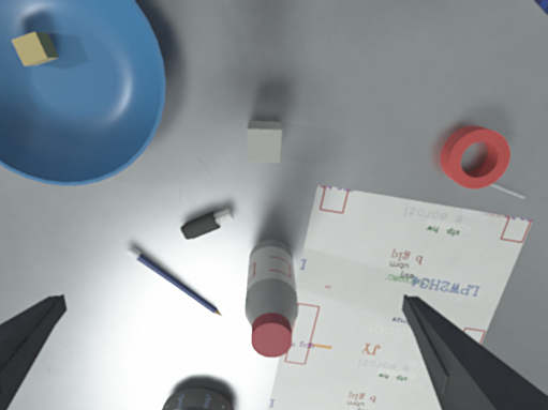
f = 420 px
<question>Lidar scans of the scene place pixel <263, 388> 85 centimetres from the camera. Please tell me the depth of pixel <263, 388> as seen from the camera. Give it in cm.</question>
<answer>85</answer>
